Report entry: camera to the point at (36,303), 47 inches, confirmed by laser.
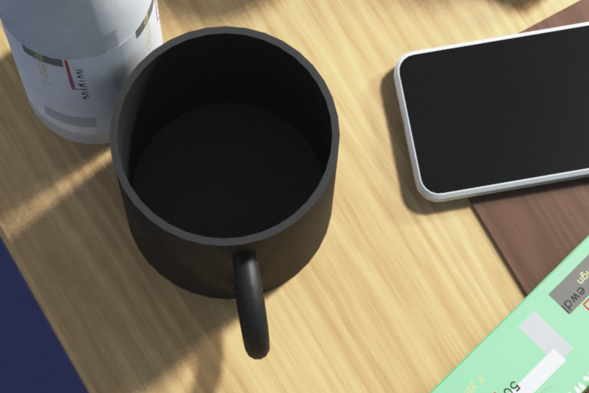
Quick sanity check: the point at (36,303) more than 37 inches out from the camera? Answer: Yes
